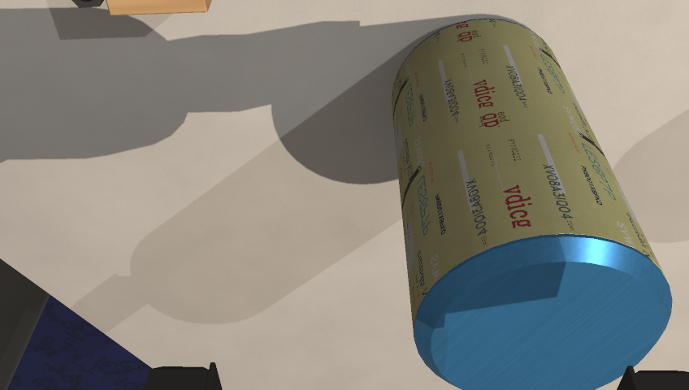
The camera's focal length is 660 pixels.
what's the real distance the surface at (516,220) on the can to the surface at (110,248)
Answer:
226 millimeters or so.
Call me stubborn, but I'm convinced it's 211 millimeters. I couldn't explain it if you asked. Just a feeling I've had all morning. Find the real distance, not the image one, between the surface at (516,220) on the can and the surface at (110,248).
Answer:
Looks like 226 millimeters.
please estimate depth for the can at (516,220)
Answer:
158 millimeters or so.
